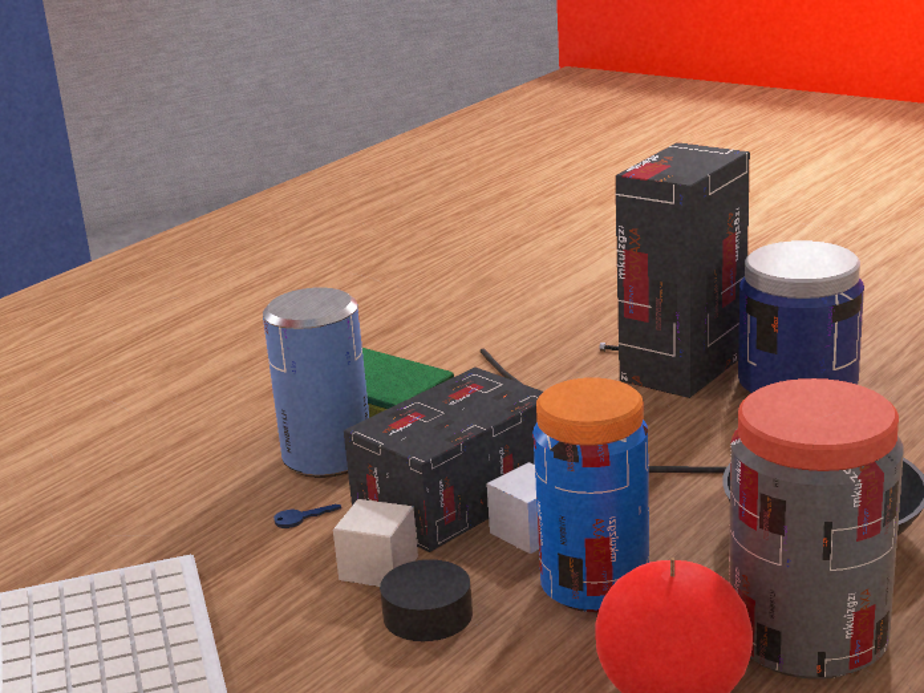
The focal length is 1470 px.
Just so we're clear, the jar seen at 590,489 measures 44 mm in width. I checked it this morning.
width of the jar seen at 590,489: 44 mm
